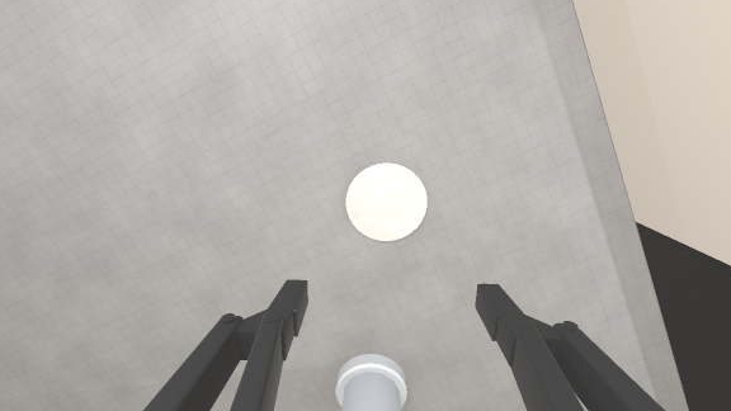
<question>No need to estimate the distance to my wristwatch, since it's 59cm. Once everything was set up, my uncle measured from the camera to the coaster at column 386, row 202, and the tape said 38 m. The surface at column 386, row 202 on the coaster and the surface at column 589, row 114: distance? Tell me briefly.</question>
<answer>About 22.4cm, straight-line.</answer>
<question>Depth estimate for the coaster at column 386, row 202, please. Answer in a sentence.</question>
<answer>About 38cm, going by the photo. Is 38 m a typo?</answer>
